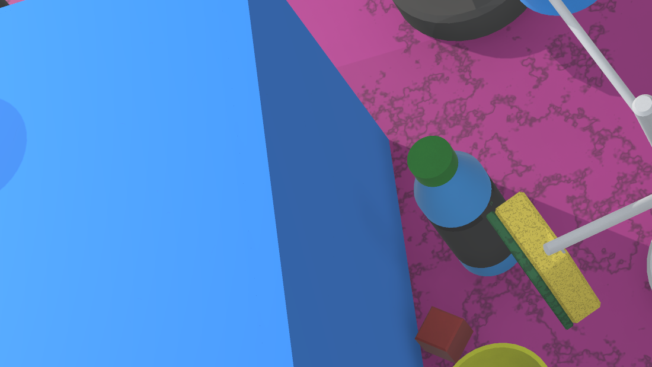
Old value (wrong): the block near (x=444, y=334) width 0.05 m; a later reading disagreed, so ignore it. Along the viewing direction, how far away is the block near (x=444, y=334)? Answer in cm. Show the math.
Actual span: about 3.2 cm
Edge pixels: (423, 323), (465, 345)
Span in pixels = sqrt((465 - 423)^2 + (345 - 323)^2) = 47 px
Focal length: about 2410 px
Depth = focal length * actual span / span in pixels = 2410 * 3.2 / 47 = 164.1 cm
